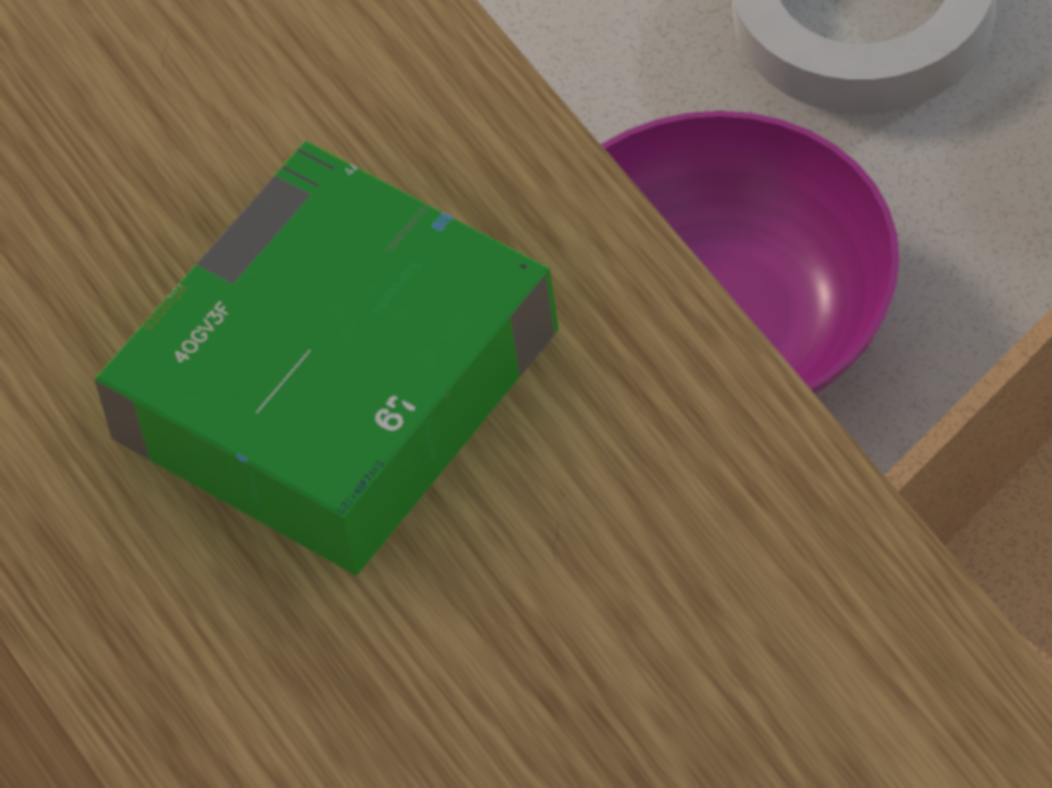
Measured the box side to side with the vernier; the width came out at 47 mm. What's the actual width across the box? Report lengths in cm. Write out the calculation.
Real span = 4.7 cm (your figure)
No estimate is needed, so the answer is 4.7 cm.
